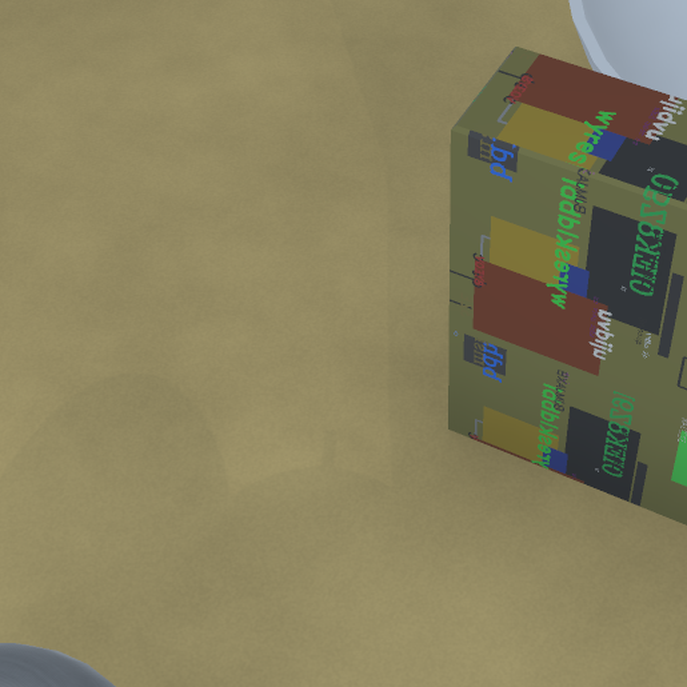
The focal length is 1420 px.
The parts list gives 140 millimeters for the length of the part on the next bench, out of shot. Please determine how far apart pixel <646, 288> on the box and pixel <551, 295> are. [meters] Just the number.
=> 0.021
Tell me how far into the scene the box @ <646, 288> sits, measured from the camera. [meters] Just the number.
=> 0.259
